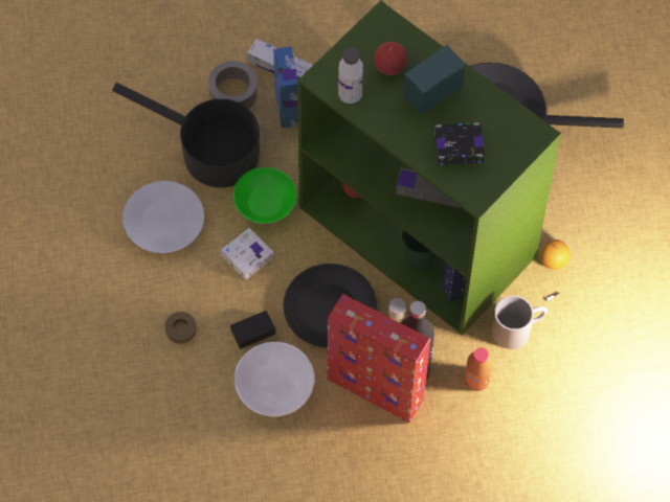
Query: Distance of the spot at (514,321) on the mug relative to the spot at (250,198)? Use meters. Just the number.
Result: 0.63
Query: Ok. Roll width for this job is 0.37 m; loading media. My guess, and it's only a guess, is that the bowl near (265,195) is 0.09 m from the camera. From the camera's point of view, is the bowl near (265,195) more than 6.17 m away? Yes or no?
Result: no
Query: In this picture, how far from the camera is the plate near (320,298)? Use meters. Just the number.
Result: 4.66
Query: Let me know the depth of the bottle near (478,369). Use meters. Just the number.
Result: 4.48
